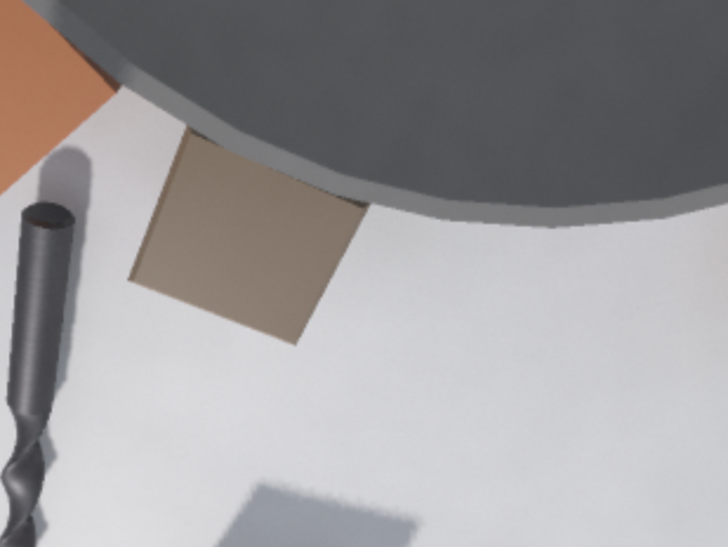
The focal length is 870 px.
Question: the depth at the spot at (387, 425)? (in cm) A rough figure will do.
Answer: 19 centimetres

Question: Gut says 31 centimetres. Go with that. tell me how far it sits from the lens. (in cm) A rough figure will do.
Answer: 19 centimetres

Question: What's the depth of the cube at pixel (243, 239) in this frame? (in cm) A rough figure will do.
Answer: 14 centimetres

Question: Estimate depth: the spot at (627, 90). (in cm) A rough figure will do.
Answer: 13 centimetres

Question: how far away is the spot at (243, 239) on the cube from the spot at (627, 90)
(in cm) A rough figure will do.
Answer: 6 centimetres

